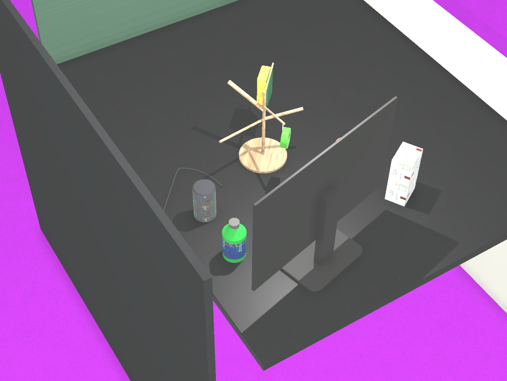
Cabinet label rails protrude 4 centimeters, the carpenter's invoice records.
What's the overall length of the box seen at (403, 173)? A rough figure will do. Roughly 19 centimeters
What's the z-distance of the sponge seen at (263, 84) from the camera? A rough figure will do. Roughly 260 centimeters
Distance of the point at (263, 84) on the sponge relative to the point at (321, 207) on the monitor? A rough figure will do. Roughly 50 centimeters
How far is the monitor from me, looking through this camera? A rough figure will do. Roughly 228 centimeters
